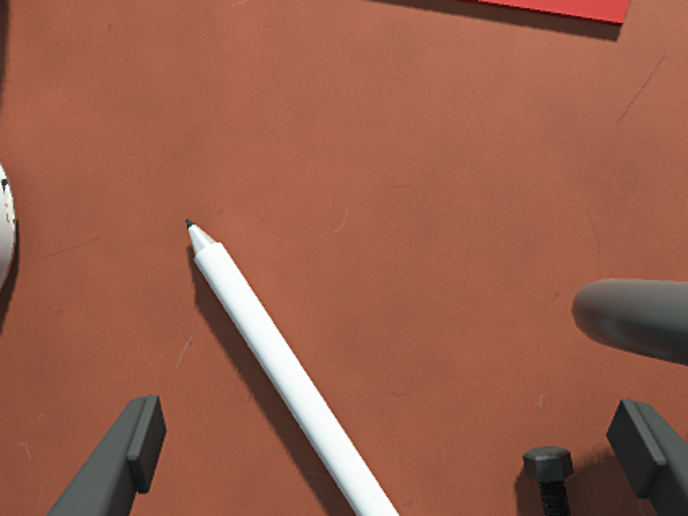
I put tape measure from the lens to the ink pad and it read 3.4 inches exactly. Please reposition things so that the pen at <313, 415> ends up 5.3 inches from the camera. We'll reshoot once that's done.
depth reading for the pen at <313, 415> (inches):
5.9
